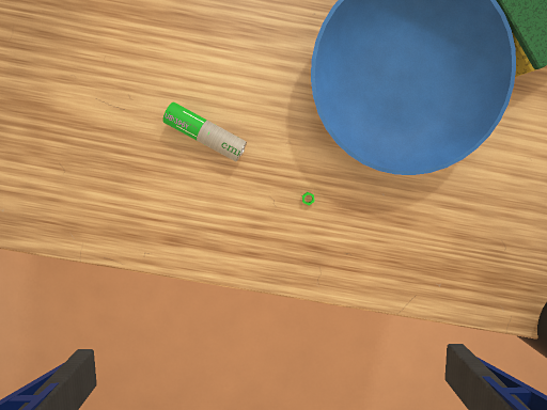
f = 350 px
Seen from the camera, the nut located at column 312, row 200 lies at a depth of 0.29 metres.
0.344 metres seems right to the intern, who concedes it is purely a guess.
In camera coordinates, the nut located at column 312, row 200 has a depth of 0.29 metres.
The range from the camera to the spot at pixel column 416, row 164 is 0.267 metres.
